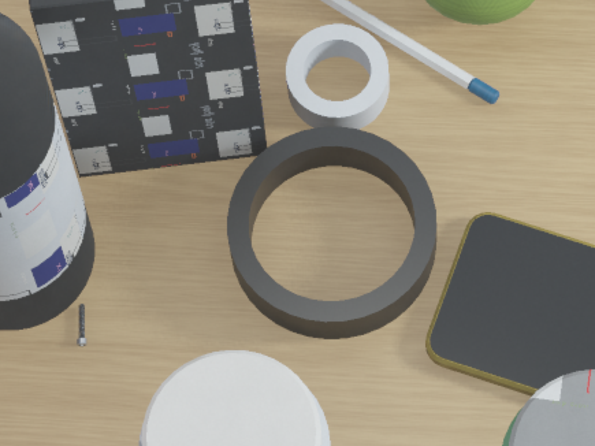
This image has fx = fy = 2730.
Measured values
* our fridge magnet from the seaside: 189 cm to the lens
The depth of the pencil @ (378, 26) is 130 cm.
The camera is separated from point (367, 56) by 129 cm.
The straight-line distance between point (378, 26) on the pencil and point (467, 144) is 7 cm.
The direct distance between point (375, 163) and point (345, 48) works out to 6 cm.
